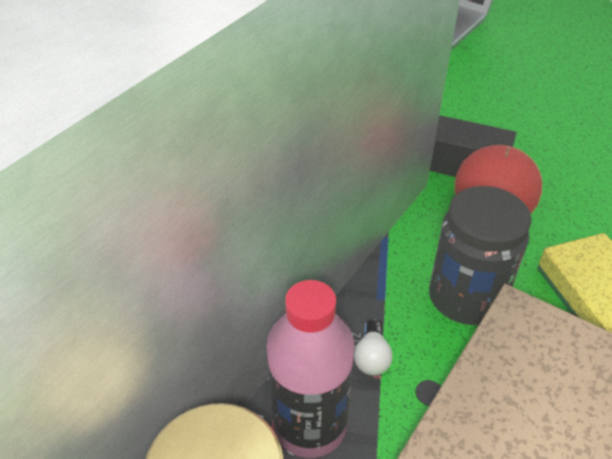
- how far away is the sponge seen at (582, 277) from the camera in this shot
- 557 mm
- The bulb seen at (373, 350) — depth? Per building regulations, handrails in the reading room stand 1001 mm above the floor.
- 503 mm
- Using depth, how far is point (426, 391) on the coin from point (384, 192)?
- 177 mm
